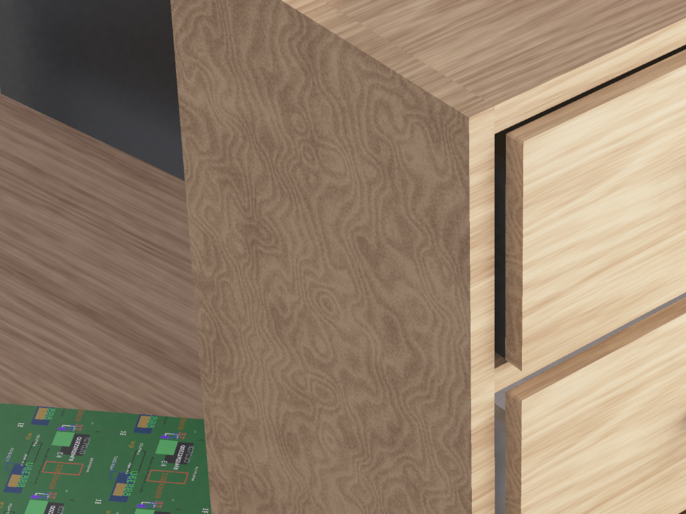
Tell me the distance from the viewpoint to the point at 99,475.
Around 1.93 m
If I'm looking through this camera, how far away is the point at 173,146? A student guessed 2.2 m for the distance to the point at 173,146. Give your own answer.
Around 2.35 m
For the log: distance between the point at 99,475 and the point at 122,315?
Around 0.21 m
